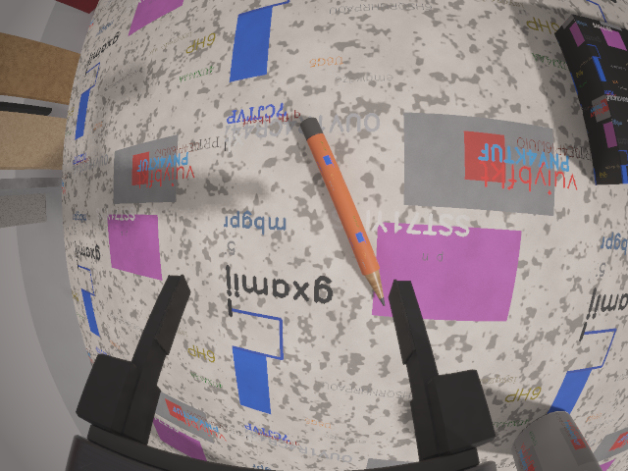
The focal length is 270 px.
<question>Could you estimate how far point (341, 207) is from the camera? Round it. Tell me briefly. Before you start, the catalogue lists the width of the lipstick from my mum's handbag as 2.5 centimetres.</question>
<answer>Its depth is about 18 centimetres.</answer>
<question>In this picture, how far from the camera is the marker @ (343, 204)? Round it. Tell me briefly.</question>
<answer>I'd say 18 centimetres.</answer>
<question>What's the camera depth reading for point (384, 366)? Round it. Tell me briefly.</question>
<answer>20 centimetres from the camera.</answer>
